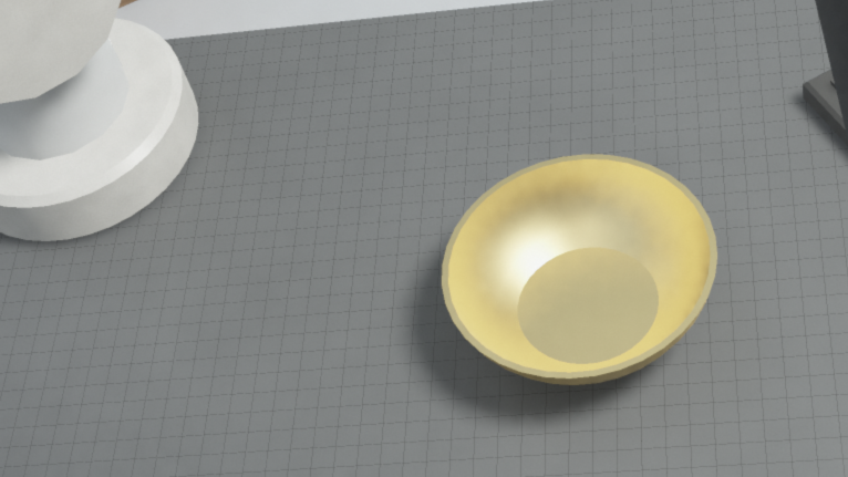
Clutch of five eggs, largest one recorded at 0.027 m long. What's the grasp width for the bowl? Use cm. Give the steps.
Distance ≈ 76.1 cm
Edge pixels: (442, 269), (715, 269)
Size in the image = 715 - 442 = 273 px
Focal length ≈ 1760 px
Real size = distance * size in the image / focal length = 76.1 * 273 / 1760 = 11.8 cm
